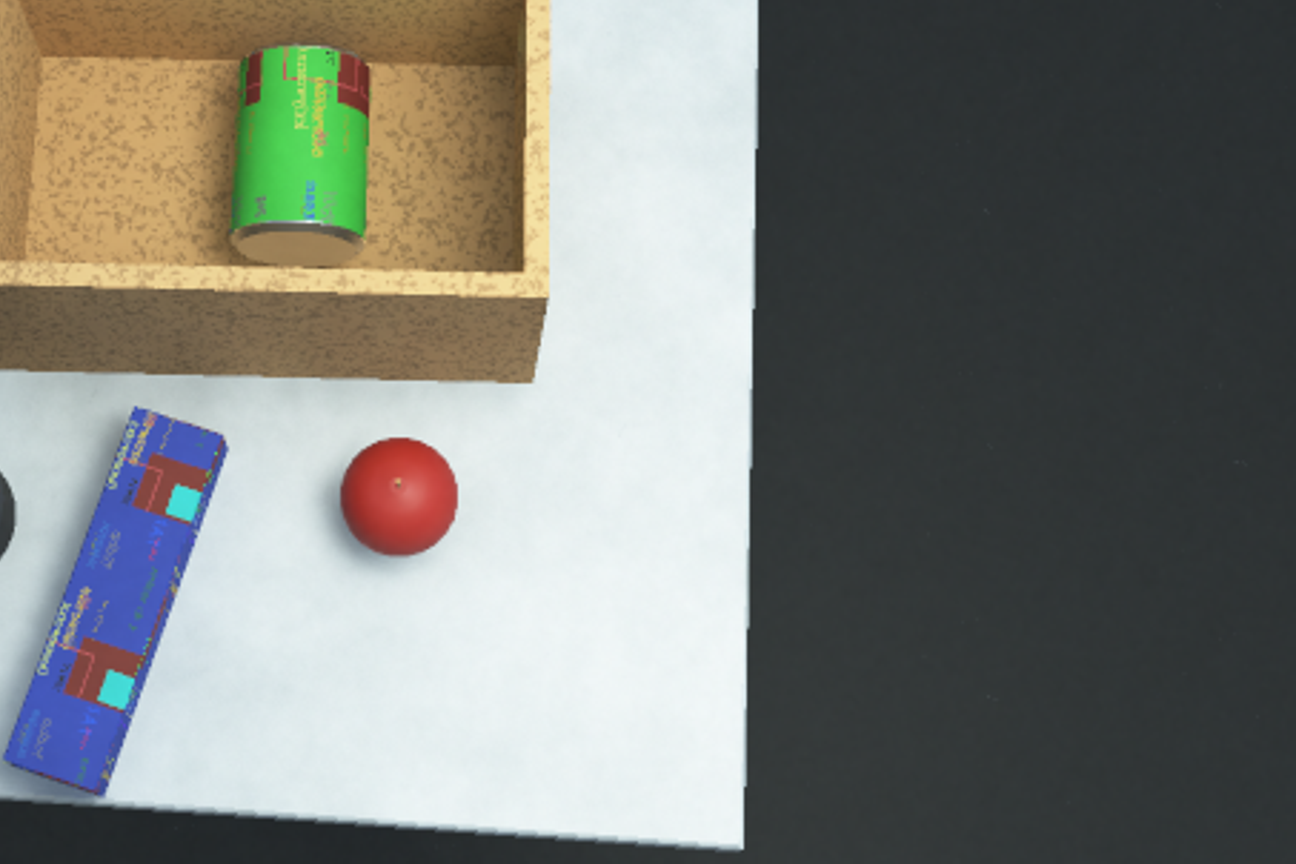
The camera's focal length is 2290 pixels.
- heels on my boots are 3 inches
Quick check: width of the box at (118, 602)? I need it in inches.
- 2.2 inches.
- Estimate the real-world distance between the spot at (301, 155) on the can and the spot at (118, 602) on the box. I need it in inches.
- 10 inches.
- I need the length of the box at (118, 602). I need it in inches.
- 7.7 inches.
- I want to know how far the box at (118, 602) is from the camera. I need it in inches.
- 47.2 inches.
